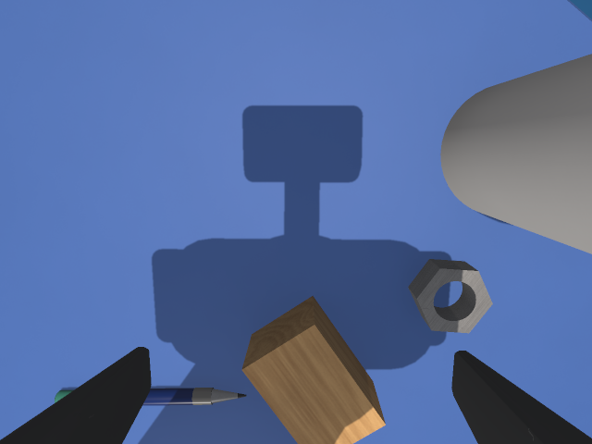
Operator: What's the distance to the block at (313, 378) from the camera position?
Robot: 183 millimeters
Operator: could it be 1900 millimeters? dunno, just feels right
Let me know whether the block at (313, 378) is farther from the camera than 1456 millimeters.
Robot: Nope
